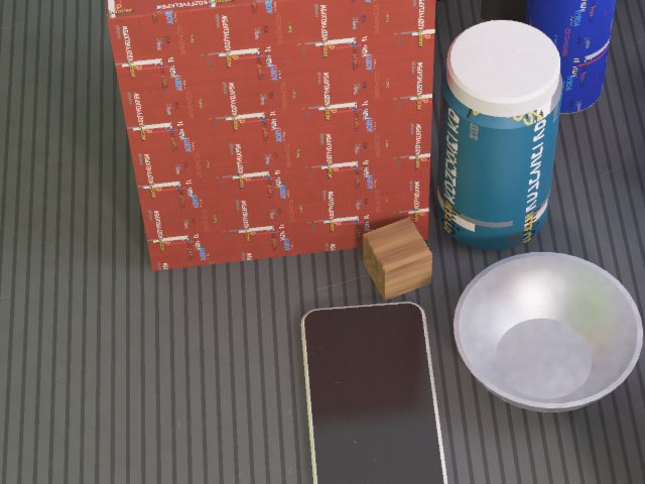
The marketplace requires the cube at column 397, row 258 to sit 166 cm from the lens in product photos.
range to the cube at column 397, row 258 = 101.3 cm.
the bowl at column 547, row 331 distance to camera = 101.2 cm.
